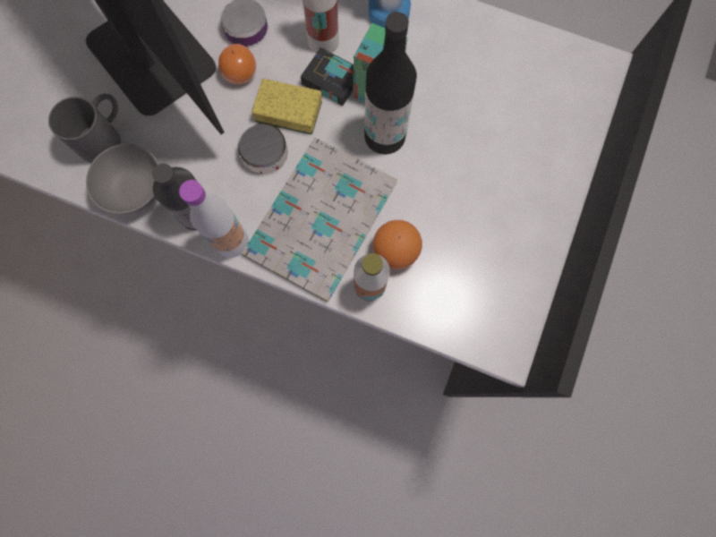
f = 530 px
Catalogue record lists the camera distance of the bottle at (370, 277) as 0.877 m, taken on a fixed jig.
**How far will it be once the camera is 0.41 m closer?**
That would be 0.467 m.

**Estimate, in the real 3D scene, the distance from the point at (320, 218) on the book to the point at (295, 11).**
It comes to 0.498 m.

